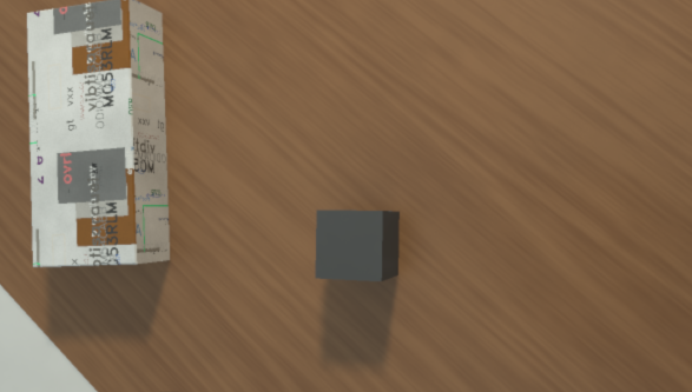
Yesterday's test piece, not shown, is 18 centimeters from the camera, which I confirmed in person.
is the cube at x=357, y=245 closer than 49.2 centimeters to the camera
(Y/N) Y.
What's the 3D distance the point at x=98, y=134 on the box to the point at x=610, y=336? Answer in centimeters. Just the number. 30.3
